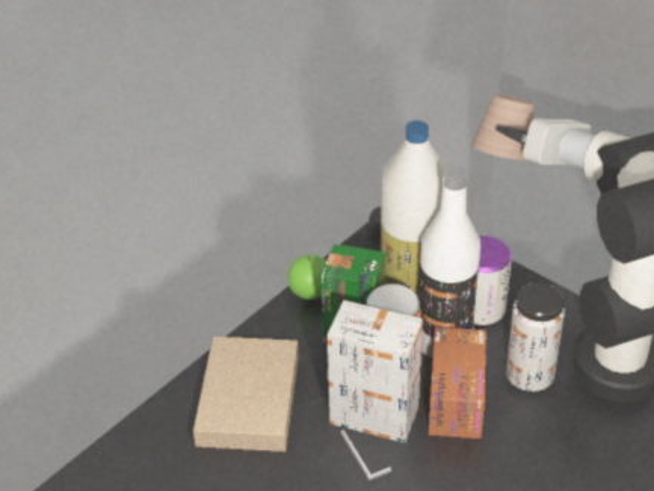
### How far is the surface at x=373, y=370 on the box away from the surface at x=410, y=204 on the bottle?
23 cm

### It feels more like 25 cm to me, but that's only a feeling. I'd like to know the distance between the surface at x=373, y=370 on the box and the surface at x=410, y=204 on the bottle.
23 cm

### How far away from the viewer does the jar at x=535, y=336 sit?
157 cm

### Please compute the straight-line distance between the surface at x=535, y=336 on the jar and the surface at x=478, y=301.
15 cm

